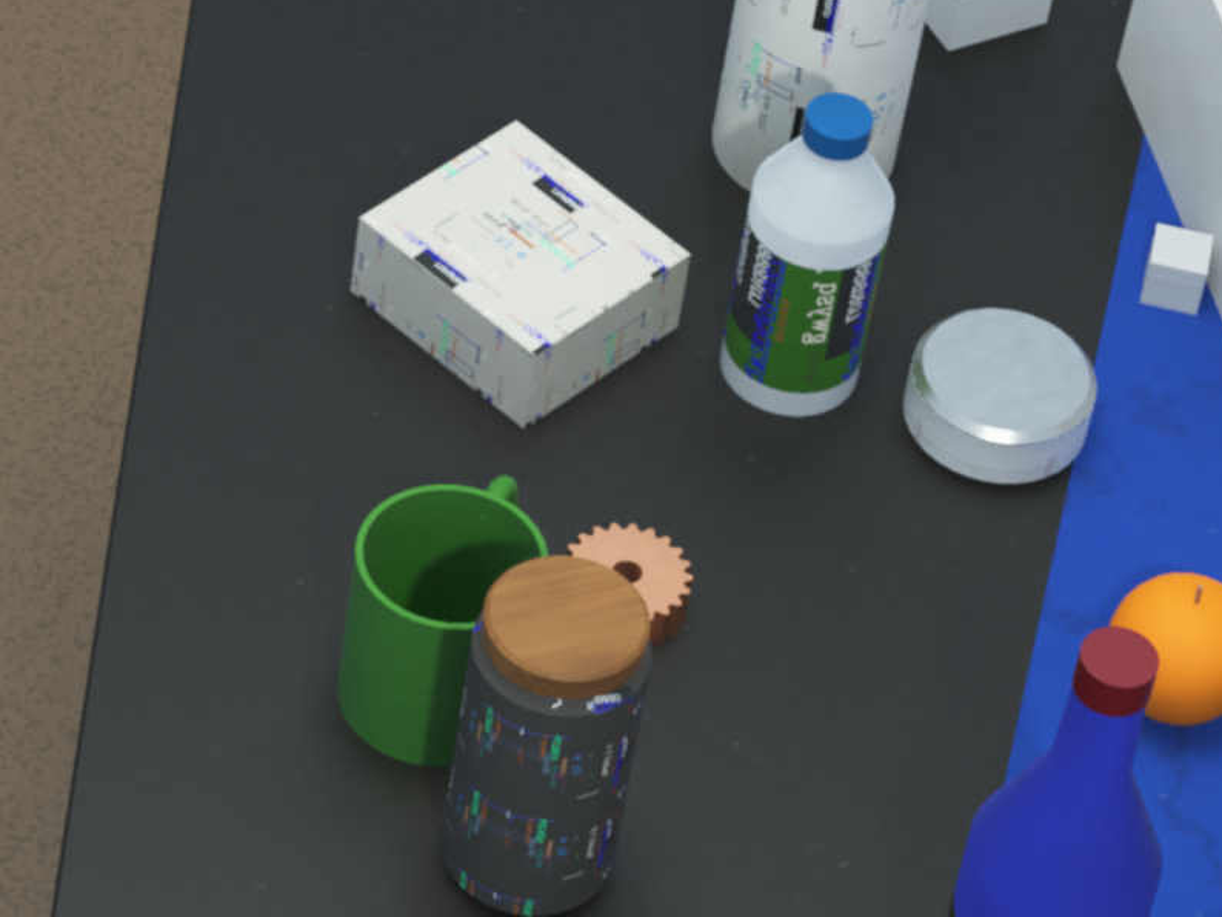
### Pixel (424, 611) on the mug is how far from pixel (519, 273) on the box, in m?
roughly 0.18 metres

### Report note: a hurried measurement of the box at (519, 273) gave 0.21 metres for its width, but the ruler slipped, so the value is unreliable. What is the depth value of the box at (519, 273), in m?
The depth is 2.58 metres.

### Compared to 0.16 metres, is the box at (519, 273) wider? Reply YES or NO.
NO

